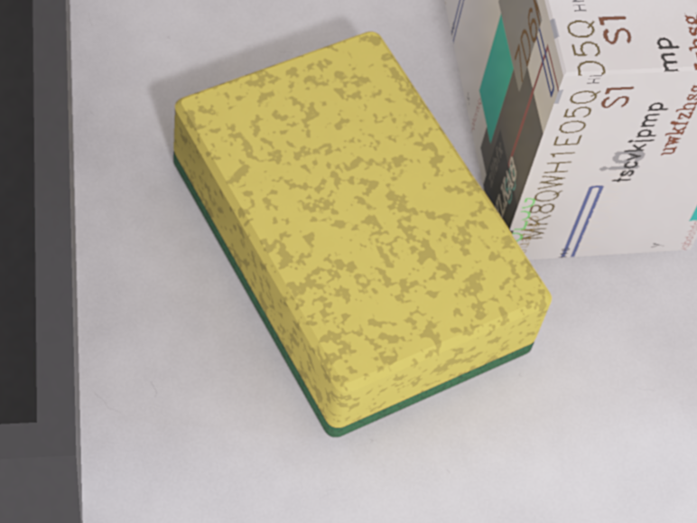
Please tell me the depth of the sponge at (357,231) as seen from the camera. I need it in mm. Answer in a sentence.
The sponge at (357,231) sits about 499 millimeters away.
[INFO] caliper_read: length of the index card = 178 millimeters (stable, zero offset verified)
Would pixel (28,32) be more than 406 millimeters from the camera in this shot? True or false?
true
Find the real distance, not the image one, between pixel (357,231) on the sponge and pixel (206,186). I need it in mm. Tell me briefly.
approx 51 millimeters
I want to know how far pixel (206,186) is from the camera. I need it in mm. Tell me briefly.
517 millimeters.
